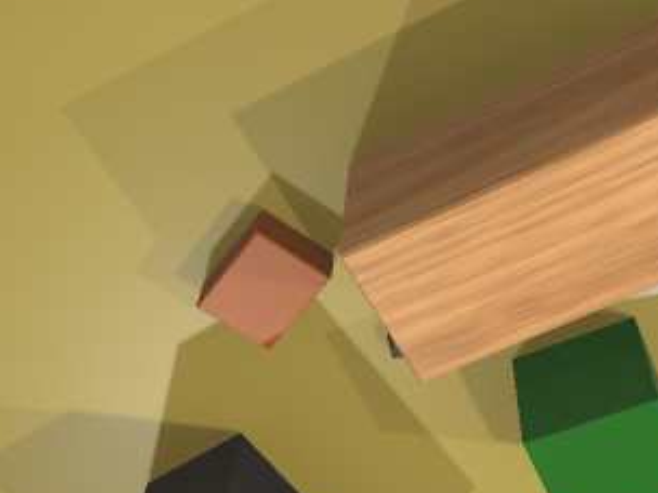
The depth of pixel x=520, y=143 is 11.4 in.
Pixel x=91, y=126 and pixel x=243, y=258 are 2.4 in apart.
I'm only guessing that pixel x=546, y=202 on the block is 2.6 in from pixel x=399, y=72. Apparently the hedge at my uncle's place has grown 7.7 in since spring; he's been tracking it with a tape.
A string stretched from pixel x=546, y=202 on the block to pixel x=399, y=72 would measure 2.8 in.
